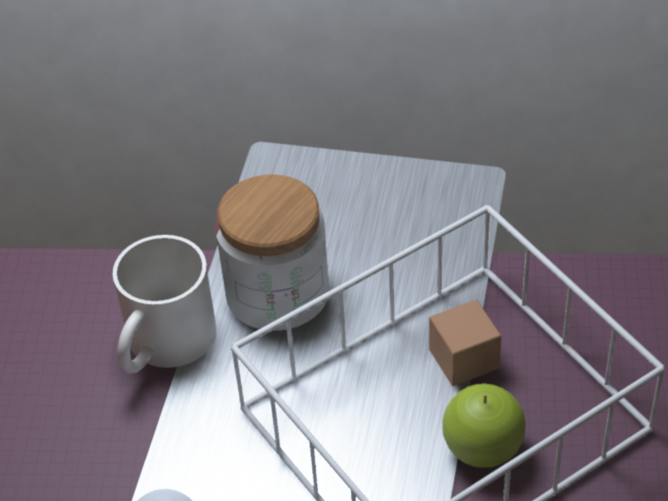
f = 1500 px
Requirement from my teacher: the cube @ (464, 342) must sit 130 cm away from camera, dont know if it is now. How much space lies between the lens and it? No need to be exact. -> Around 120 cm
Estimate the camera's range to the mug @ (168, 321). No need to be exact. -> Around 121 cm
